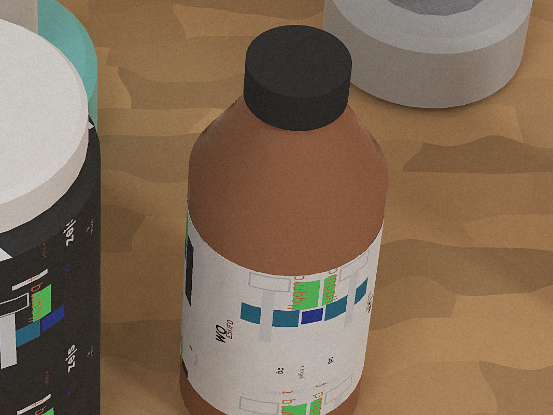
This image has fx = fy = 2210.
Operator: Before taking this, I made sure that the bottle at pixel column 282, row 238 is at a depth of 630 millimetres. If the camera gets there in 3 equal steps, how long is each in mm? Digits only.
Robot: 210
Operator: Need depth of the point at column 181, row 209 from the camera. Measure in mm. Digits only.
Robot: 774
